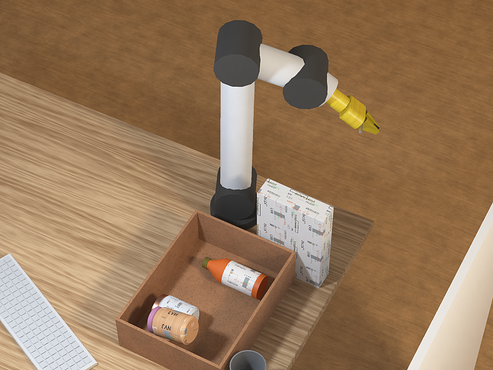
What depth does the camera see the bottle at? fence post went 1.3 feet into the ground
10.4 feet.

